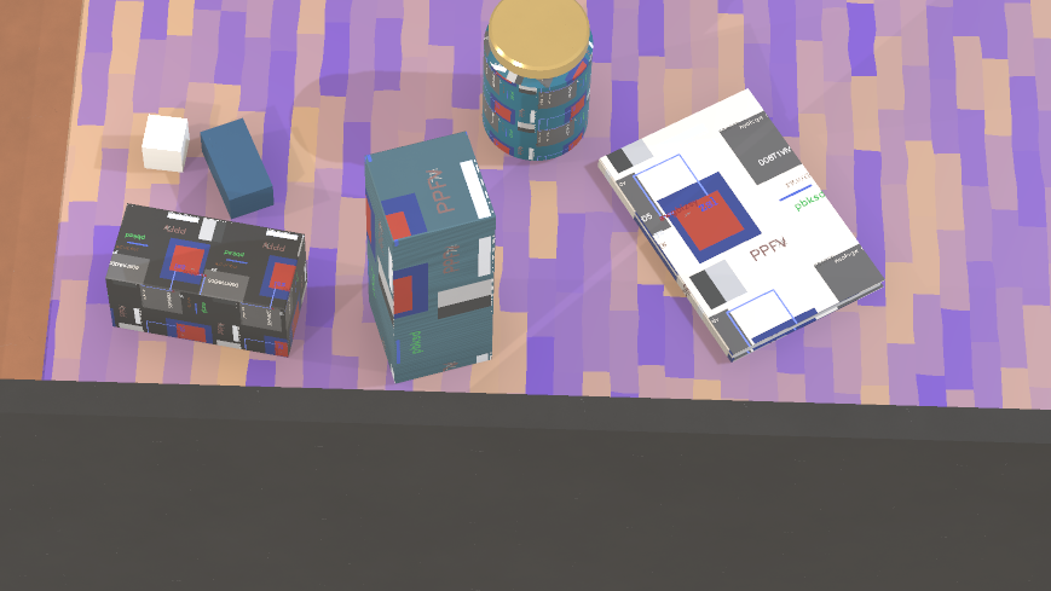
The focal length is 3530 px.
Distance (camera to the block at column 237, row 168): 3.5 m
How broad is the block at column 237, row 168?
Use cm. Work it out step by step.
Distance from the camera = 350.0 cm, as given
Opposite edges: (213, 178), (260, 158)
Apparent size = sqrt((260 - 213)^2 + (178 - 158)^2) = 51 px
Physical size = distance from the camera * apparent size / focal length = 350.0 * 51 / 3530 = 5.1 cm
